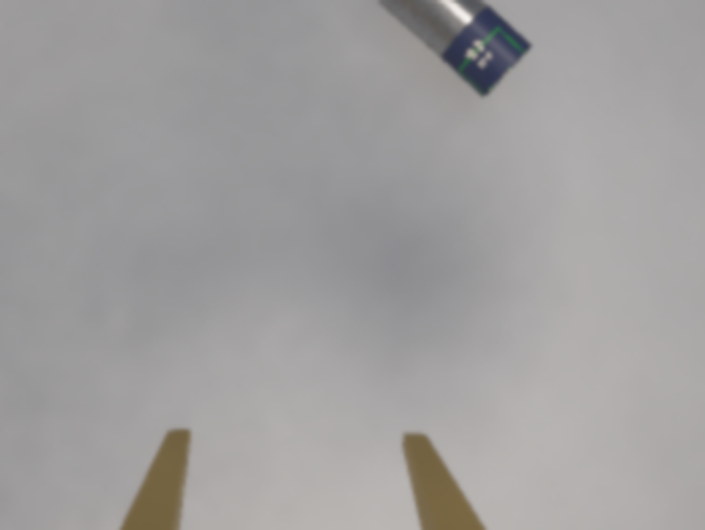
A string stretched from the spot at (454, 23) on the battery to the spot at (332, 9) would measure 47 millimeters.
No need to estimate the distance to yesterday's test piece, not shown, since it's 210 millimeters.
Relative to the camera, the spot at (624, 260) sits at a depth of 257 millimeters.
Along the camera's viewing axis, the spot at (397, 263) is 240 millimeters out.
